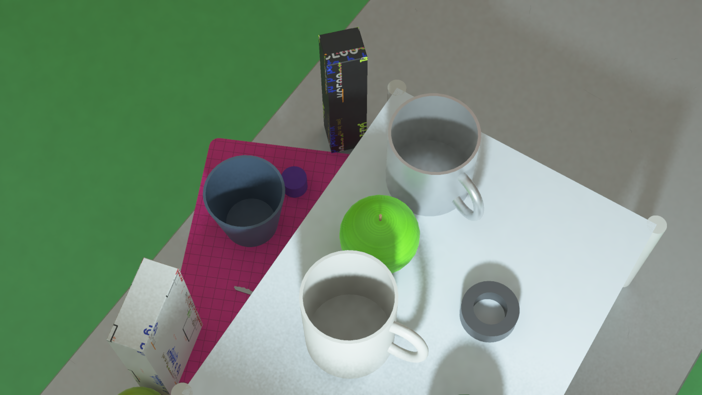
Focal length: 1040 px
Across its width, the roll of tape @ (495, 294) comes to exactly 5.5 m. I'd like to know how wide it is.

That 5.5 m doesn't fit this picture. I'd estimate 5.5 centimeters.

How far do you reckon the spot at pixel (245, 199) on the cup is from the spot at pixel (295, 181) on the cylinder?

6.3 centimeters

